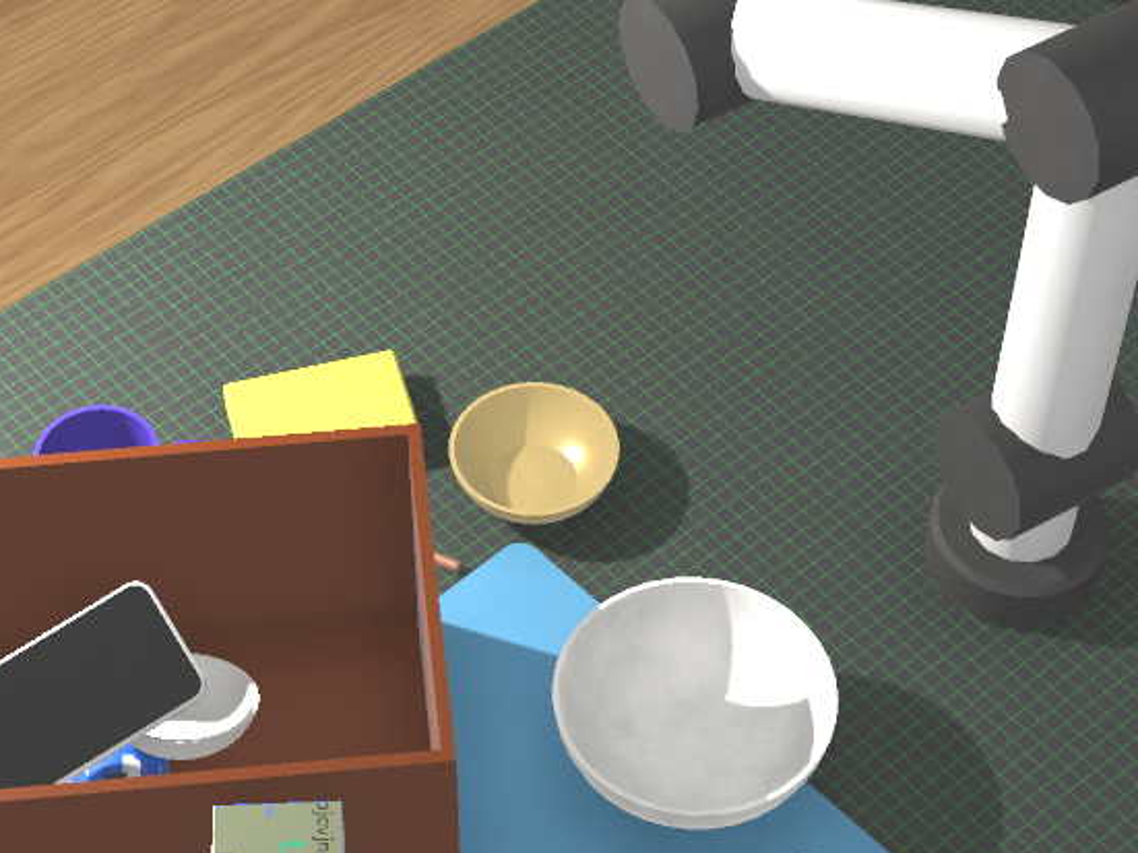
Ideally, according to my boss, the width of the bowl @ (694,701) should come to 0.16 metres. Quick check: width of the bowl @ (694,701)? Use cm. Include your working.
Depth ≈ 143.2 cm
Edges: (554, 703), (837, 703)
Span in pixels = 837 - 554 = 283 px
Focal length ≈ 2770 px
Real span = depth × span in pixels / focal length = 143.2 × 283 / 2770 = 14.6 cm
